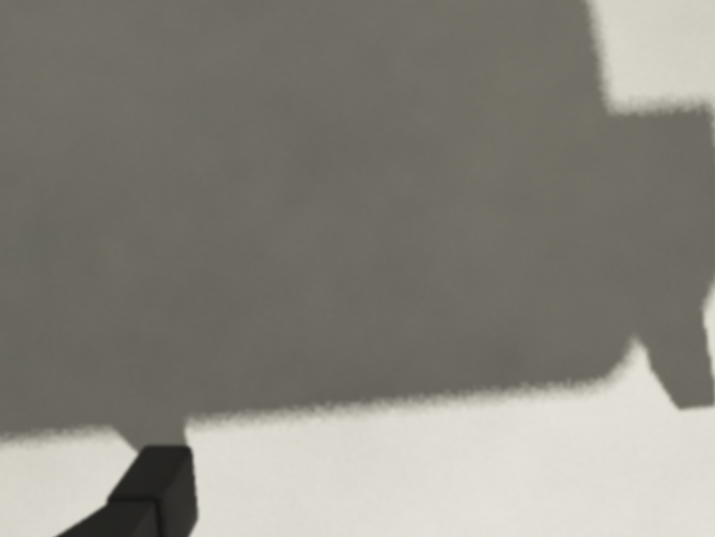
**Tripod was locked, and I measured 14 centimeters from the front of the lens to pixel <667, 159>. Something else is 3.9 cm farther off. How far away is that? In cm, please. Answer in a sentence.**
That would be 17.9 cm.

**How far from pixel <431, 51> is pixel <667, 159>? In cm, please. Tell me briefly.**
3.9 cm

